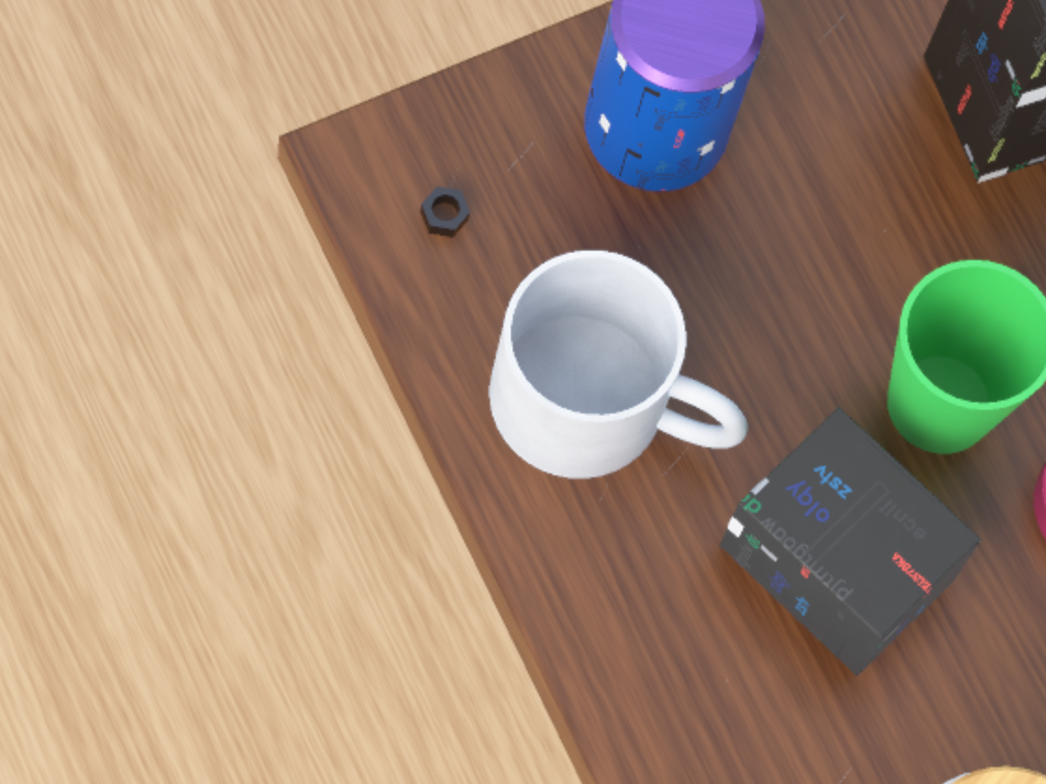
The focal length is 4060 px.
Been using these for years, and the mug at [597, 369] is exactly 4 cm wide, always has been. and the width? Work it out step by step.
Real size = 4.0 cm (as stated)
So the width is 4.0 cm.
